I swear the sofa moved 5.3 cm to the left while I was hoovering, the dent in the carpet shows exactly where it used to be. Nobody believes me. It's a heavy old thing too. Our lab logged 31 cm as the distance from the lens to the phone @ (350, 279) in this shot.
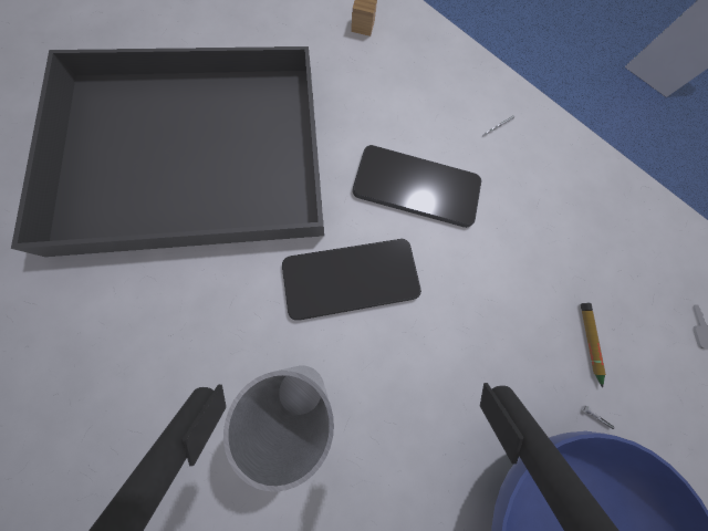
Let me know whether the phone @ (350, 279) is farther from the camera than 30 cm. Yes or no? yes
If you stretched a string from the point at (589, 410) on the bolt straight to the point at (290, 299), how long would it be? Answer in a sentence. The direct distance between the point at (589, 410) on the bolt and the point at (290, 299) works out to 35.3 cm.
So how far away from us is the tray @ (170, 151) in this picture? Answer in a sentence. The range from the camera to the tray @ (170, 151) is 33.9 cm.
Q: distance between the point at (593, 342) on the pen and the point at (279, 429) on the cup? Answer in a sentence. The direct distance between the point at (593, 342) on the pen and the point at (279, 429) on the cup works out to 35.8 cm.
